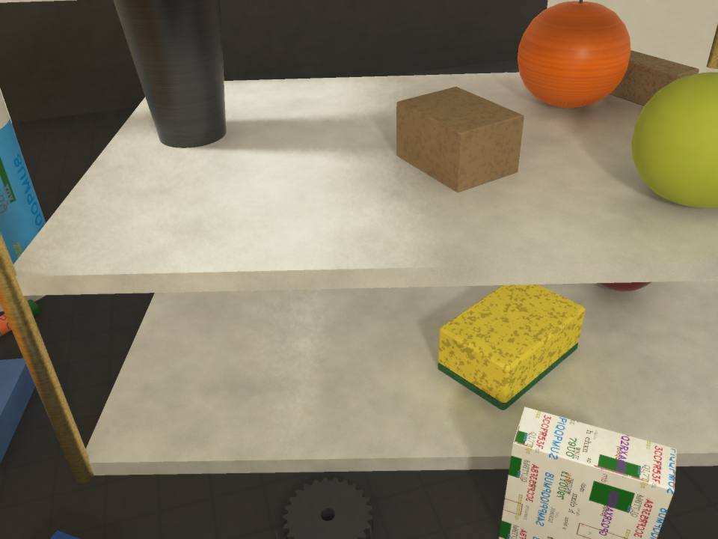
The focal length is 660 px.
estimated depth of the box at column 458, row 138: 38.7 cm
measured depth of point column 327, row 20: 101.6 cm
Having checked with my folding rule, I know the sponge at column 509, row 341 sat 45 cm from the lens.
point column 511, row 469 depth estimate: 34.7 cm
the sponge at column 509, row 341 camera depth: 45 cm
